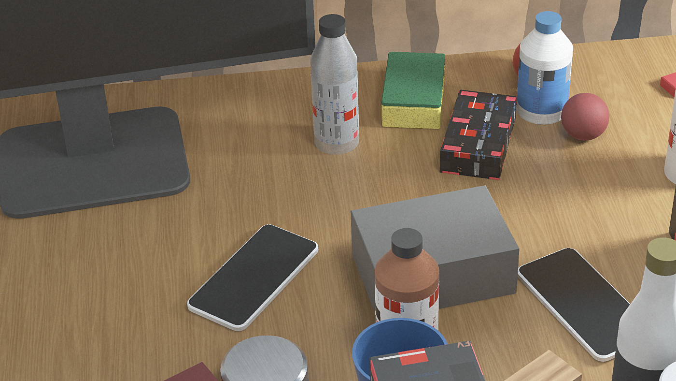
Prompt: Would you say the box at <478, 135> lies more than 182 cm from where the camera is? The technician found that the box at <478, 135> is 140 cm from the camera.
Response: no

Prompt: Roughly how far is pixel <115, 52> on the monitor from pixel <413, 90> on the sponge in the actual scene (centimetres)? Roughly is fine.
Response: 31 cm

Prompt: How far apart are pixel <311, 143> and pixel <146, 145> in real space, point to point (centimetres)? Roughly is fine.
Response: 17 cm

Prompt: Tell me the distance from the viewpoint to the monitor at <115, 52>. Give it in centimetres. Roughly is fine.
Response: 135 cm

